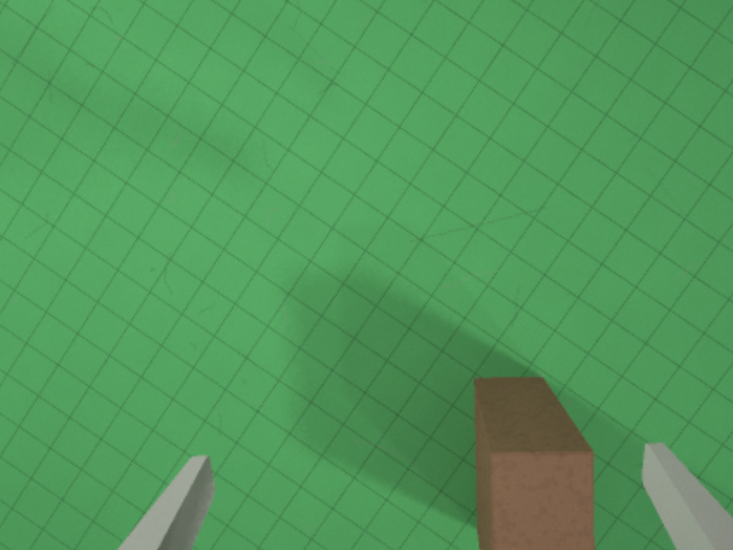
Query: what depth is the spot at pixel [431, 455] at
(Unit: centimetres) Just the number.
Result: 27.8
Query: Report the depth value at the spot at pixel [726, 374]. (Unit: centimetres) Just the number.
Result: 26
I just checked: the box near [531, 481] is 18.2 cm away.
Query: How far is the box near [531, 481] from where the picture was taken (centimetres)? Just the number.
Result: 18.2
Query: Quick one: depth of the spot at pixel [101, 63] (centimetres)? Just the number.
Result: 28.2
